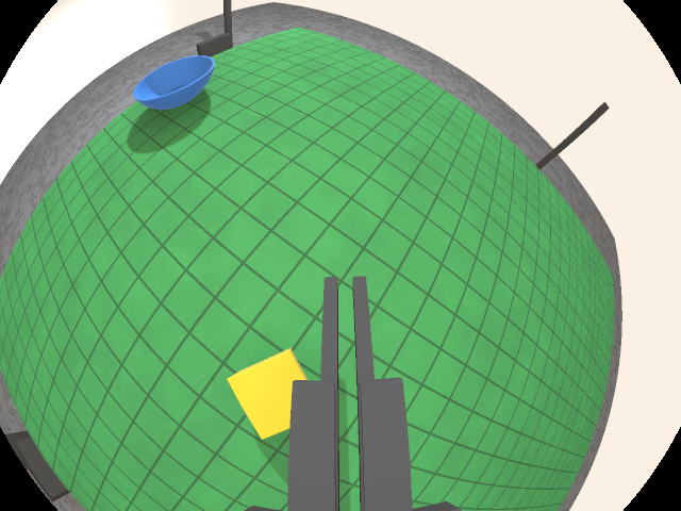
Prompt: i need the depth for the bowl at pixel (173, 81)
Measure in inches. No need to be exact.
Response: Its depth is about 9 inches.

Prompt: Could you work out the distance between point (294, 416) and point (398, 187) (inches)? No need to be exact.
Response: That's roughly 8 inches.

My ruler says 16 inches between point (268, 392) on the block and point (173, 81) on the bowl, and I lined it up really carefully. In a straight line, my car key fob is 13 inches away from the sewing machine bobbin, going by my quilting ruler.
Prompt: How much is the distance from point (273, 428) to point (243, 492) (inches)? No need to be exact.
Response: I get 4 inches.

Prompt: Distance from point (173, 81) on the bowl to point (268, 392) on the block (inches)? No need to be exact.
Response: 16 inches, going by the figure you gave.

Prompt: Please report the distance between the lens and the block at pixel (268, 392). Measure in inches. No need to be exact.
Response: The depth is 4 inches.

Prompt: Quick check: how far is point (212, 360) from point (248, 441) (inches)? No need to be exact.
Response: Straight line: 3 inches.

